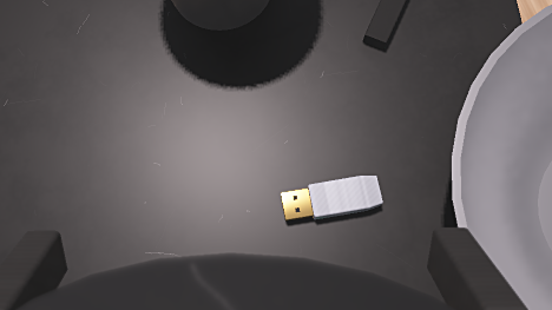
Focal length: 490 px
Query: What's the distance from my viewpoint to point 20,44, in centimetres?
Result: 23.5 centimetres
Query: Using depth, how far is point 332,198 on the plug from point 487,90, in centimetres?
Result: 7.2 centimetres
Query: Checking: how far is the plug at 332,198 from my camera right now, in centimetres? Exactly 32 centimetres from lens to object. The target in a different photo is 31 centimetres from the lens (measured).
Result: 32 centimetres
